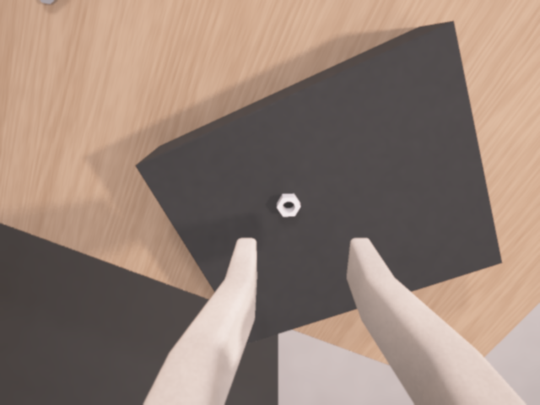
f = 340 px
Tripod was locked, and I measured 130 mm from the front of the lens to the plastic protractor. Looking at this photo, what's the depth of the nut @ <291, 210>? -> 165 mm
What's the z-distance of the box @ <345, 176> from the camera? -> 161 mm
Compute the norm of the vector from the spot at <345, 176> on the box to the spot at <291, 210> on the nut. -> 30 mm
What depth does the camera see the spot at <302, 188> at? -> 164 mm
